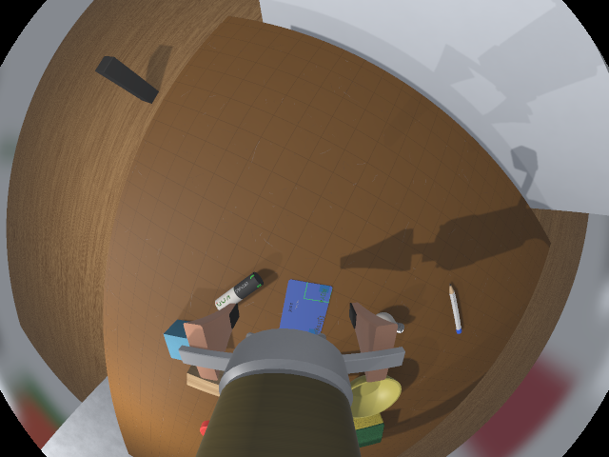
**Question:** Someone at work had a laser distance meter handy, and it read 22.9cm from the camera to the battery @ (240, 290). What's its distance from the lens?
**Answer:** 22.9cm

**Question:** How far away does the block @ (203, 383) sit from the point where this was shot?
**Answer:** around 22.5cm

